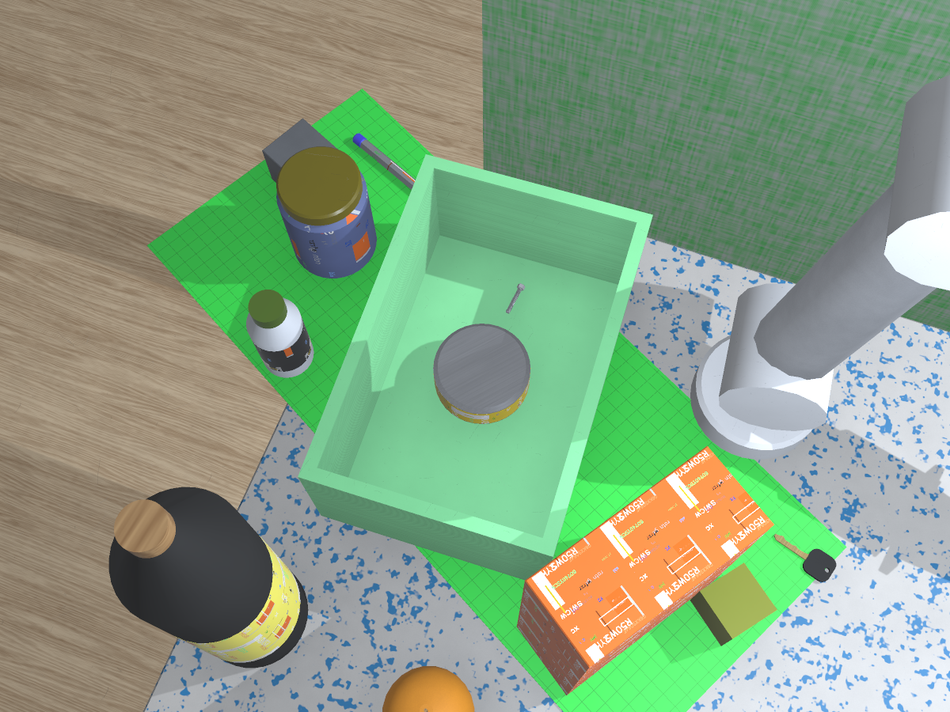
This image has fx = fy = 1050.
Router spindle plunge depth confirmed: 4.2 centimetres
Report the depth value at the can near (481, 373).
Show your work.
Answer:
Physical size ≈ 8.3 cm
Edges: (434, 373), (530, 373)
Apparent size = 530 - 434 = 96 px
Distance = focal length · physical size / apparent size = 1050 · 8.3 / 96 = 90.8 cm
